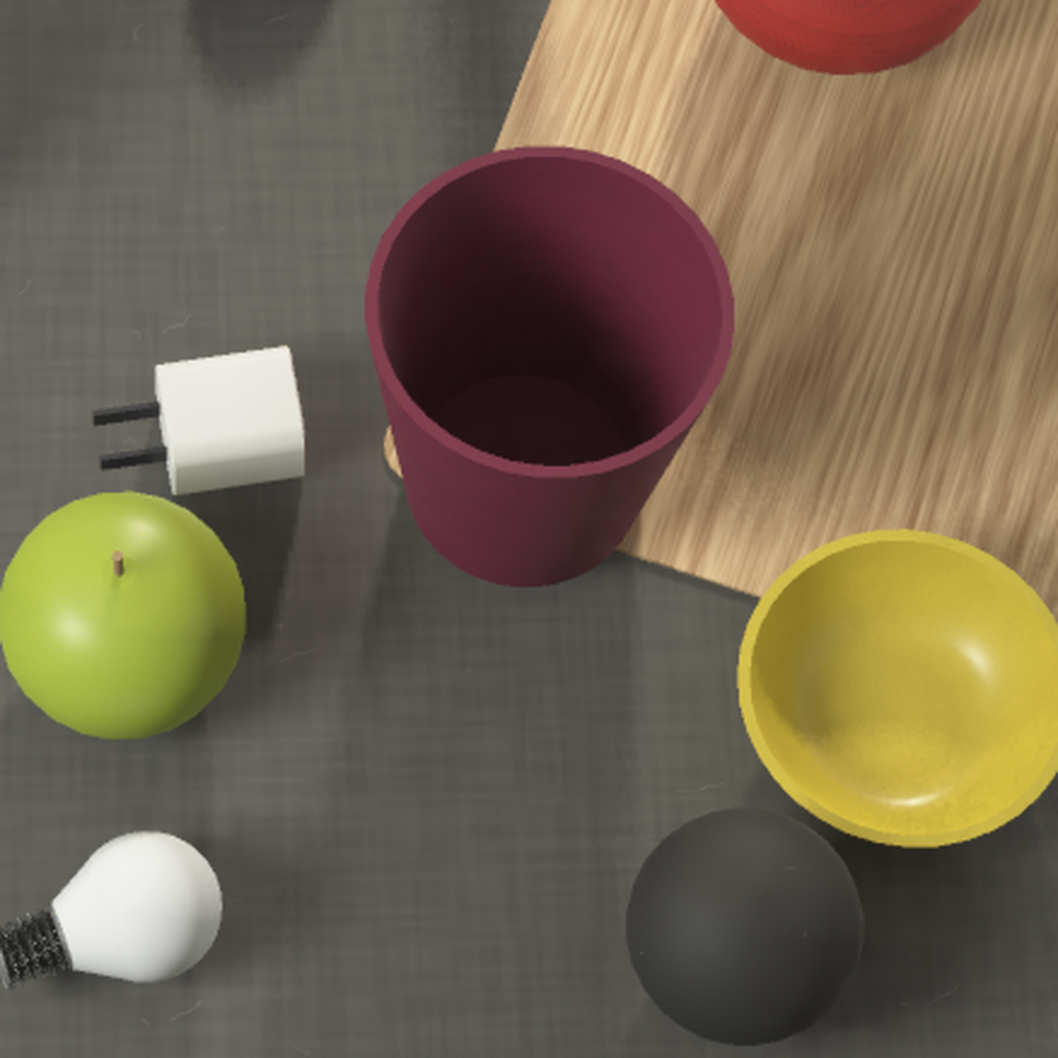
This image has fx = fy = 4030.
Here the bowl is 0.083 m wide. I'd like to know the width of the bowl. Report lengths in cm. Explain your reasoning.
Real size ≈ 8.3 cm, as given
Answer: 8.3 cm
